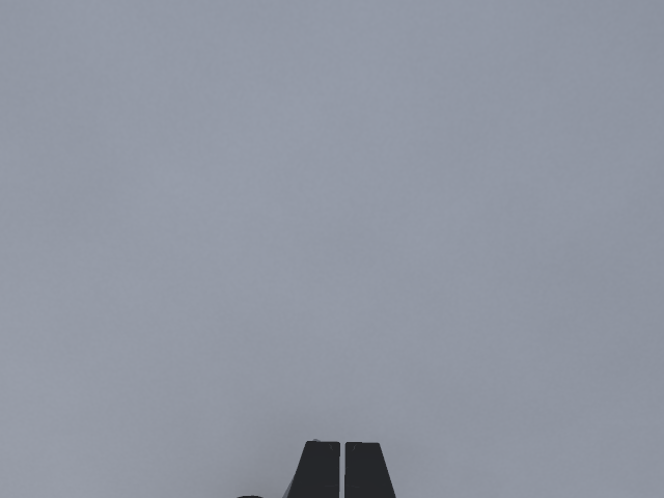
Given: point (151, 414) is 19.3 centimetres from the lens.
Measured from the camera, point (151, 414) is 19.3 centimetres away.
